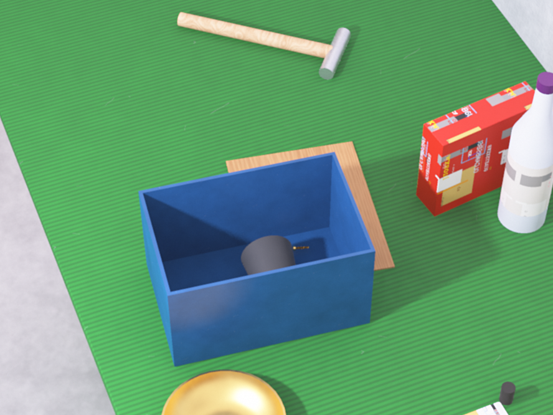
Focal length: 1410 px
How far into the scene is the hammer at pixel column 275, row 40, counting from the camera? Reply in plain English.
The hammer at pixel column 275, row 40 has a depth from the camera of 2.5 m.
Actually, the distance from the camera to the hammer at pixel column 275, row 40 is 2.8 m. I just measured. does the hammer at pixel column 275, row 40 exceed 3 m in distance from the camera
No
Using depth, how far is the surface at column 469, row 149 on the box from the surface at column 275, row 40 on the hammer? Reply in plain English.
From the surface at column 469, row 149 on the box to the surface at column 275, row 40 on the hammer it is 0.55 m.
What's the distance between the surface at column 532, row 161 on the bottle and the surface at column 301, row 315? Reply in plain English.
Between the surface at column 532, row 161 on the bottle and the surface at column 301, row 315, the distance is 0.47 m.
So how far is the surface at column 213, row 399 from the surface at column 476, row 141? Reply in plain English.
The straight-line distance between the surface at column 213, row 399 and the surface at column 476, row 141 is 0.64 m.
